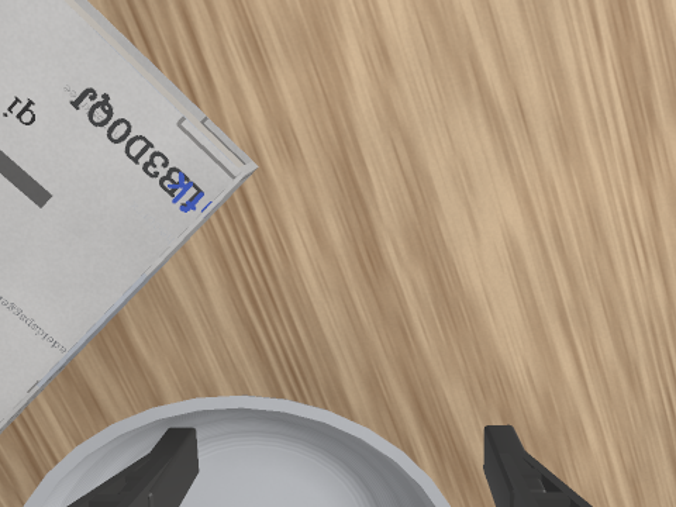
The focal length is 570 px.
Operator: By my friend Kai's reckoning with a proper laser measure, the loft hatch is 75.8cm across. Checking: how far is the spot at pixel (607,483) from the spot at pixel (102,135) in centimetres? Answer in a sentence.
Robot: As the crow flies, the spot at pixel (607,483) to the spot at pixel (102,135) is 16.1 centimeters.
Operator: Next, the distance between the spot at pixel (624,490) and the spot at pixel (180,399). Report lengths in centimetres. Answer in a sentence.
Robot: The spot at pixel (624,490) and the spot at pixel (180,399) are 12.9 centimeters apart.
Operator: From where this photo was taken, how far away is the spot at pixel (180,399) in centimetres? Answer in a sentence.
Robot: The depth of the spot at pixel (180,399) is 15.5 centimeters.
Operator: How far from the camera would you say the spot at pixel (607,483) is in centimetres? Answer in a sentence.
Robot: The spot at pixel (607,483) sits 16.1 centimeters from the camera.
